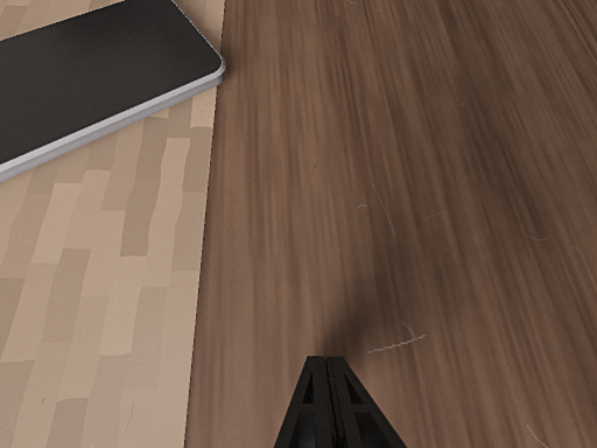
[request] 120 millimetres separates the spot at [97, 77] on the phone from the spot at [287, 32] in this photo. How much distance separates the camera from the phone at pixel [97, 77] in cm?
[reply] That's 17.4 cm.
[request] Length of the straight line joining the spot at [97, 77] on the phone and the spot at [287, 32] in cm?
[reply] You said it's 12 cm.
